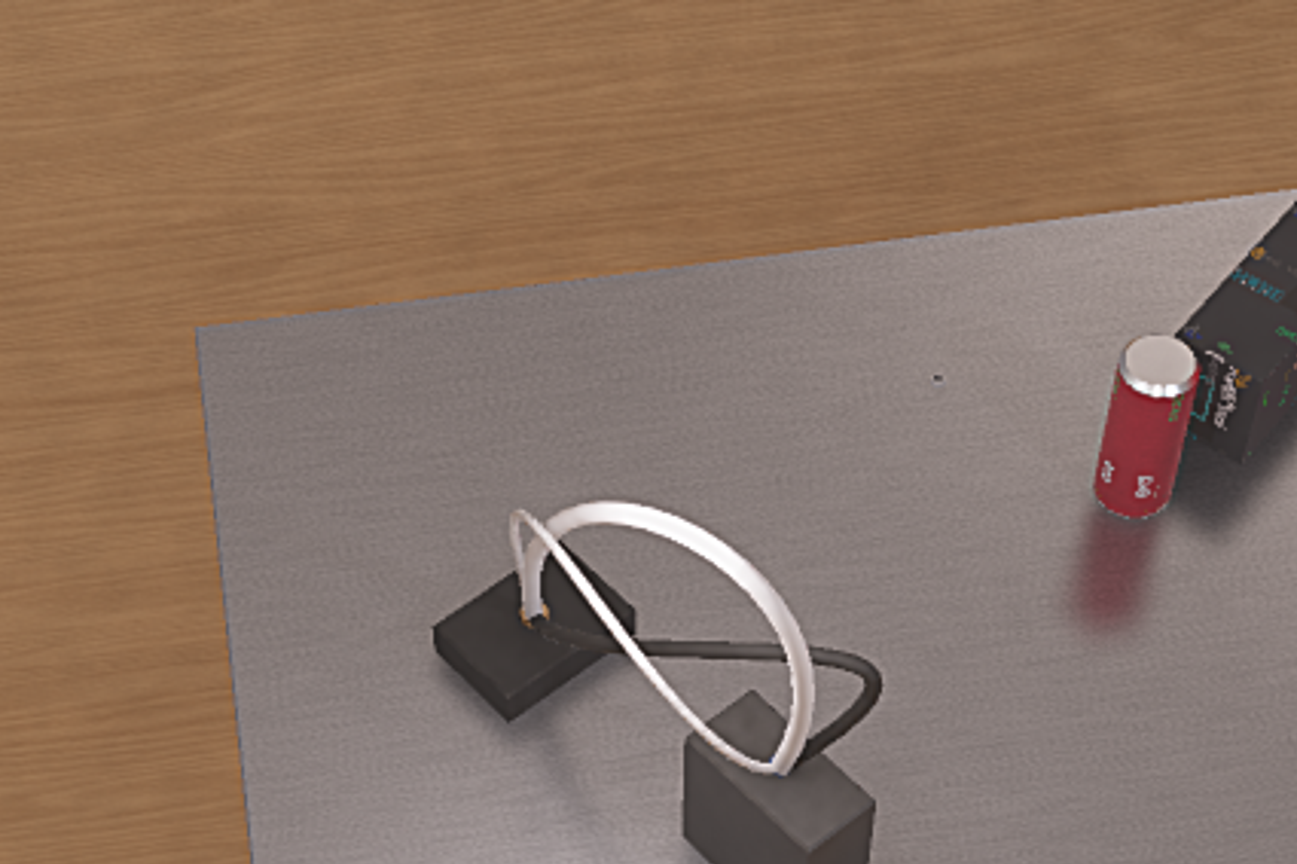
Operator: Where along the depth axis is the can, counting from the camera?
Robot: The camera is 1.91 meters from the can.
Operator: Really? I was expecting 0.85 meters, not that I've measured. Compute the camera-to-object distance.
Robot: It's about 1.91 meters away.
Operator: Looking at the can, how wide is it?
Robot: Looks like 0.05 meters.
